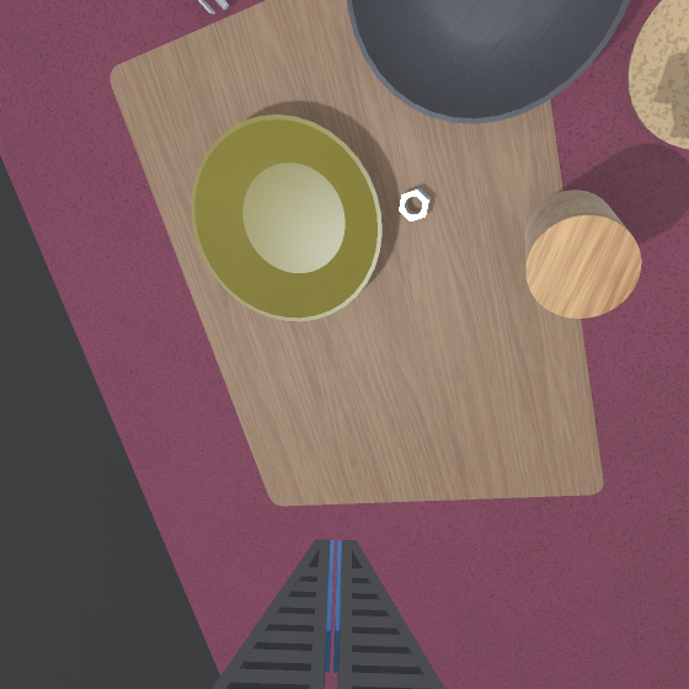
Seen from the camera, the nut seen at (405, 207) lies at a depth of 14.9 inches.
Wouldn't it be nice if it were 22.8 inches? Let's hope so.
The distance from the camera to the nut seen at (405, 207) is 14.9 inches.
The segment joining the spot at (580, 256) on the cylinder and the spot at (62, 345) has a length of 25.4 inches.
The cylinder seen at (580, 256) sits 11.1 inches from the camera.
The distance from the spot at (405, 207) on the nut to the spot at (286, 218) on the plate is 3.7 inches.
